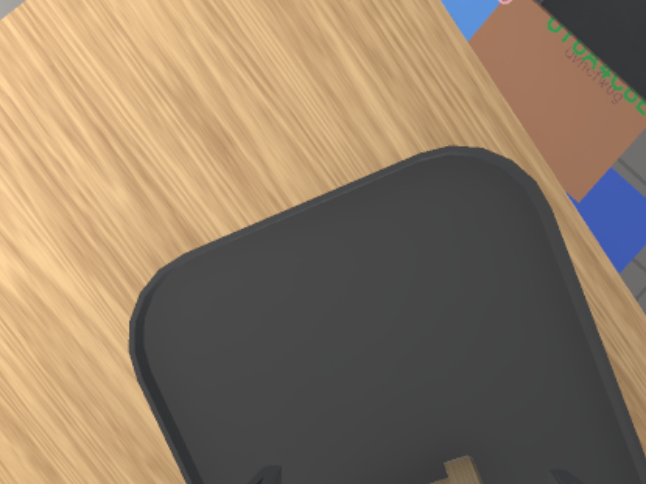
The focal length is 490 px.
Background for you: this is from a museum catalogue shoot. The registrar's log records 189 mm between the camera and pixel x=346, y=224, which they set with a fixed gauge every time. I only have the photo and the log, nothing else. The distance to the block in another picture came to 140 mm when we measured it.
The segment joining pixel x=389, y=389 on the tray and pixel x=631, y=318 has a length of 101 mm.
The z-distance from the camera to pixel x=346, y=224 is 189 mm.
